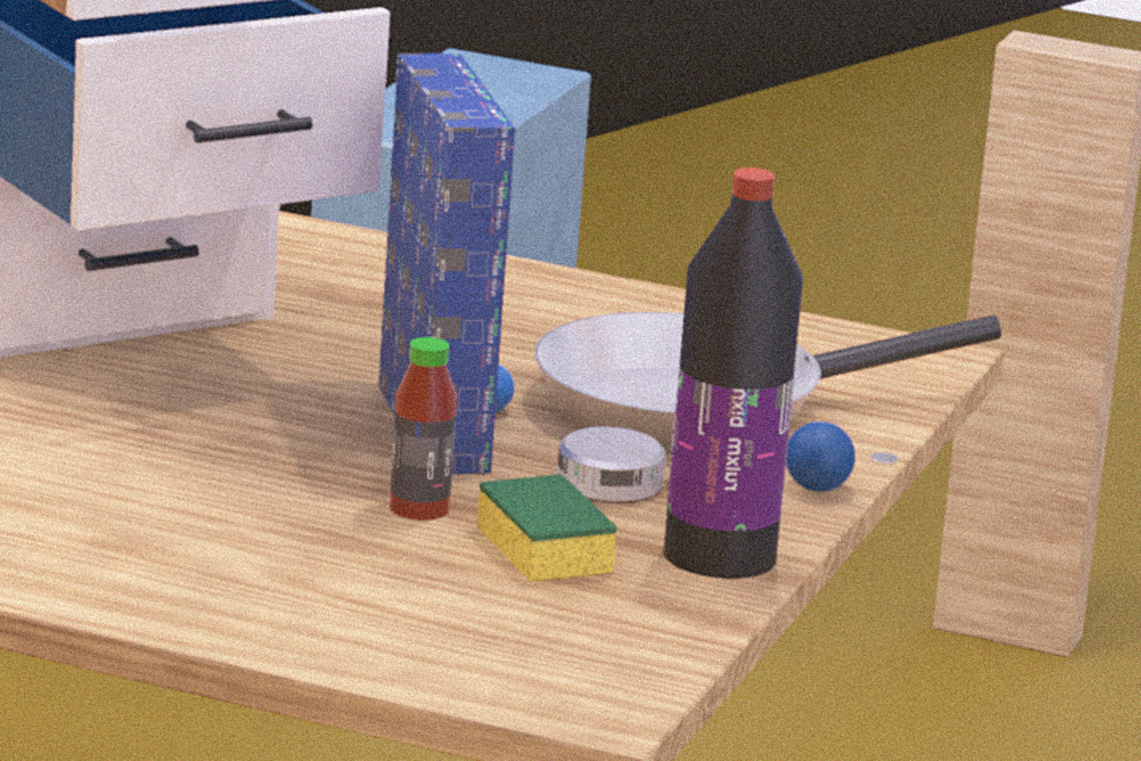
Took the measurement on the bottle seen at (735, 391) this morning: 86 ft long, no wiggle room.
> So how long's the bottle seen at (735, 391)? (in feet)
That 86 ft doesn't fit this picture. I'd estimate 1 ft.
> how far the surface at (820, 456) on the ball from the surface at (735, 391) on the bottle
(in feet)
~0.7 ft.
